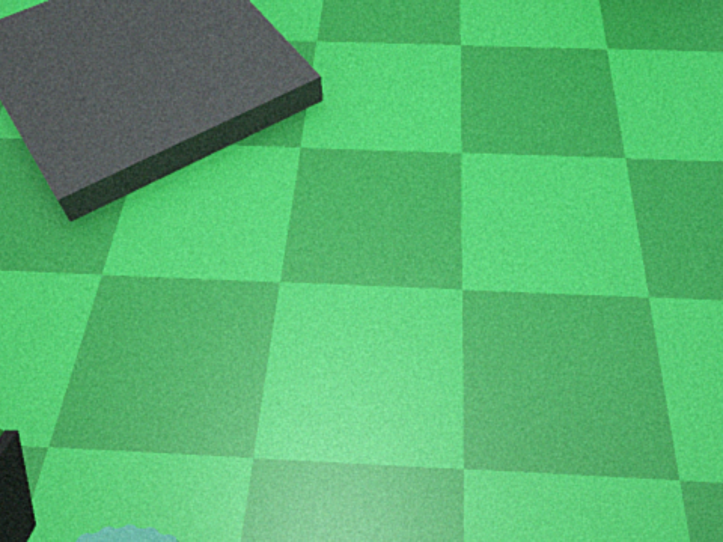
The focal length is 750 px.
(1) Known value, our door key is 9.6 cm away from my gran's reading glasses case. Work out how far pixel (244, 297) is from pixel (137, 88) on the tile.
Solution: About 7.7 cm.
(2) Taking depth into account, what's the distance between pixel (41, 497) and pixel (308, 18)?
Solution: Estimated: 16.8 cm.
